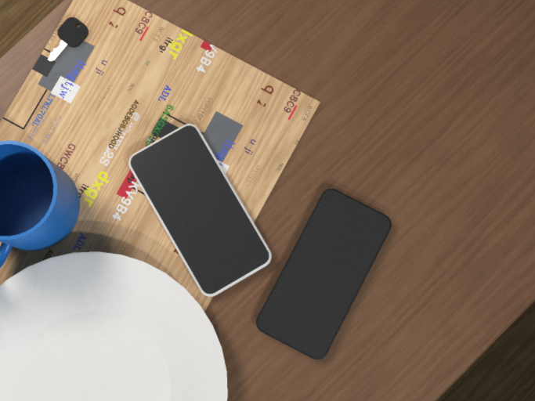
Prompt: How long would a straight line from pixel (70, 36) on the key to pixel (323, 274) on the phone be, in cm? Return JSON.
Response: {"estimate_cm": 32.9}

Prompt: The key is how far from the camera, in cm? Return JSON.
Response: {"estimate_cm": 103.7}

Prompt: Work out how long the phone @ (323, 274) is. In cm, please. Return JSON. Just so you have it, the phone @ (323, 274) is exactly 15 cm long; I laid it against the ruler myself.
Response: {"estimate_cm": 15}

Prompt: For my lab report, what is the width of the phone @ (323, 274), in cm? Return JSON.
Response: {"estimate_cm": 7.2}

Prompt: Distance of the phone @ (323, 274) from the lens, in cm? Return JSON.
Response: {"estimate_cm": 102.4}

